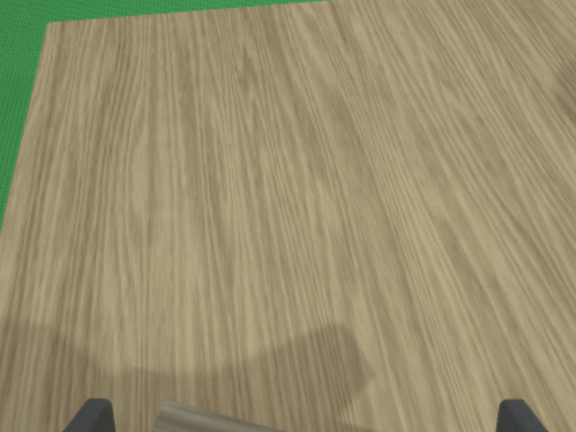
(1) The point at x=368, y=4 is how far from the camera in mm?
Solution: 371 mm
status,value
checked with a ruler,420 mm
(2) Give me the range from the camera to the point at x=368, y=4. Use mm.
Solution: 420 mm
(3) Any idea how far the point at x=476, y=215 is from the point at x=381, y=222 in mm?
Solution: 52 mm
